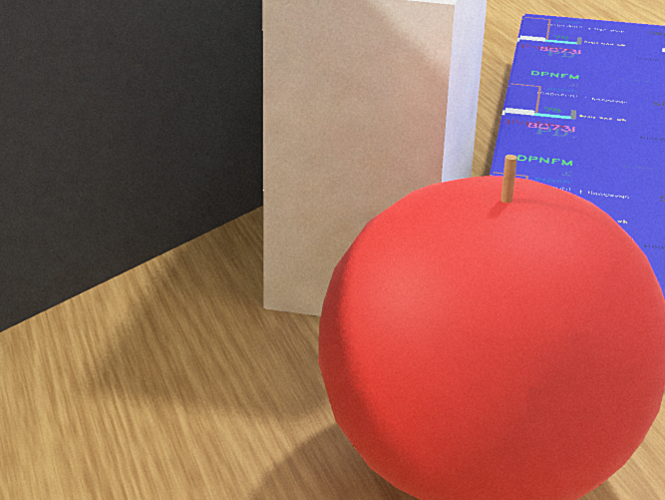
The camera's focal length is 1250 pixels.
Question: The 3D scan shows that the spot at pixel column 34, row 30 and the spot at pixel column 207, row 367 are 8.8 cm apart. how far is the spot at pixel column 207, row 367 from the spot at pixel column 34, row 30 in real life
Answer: 8.8 cm.

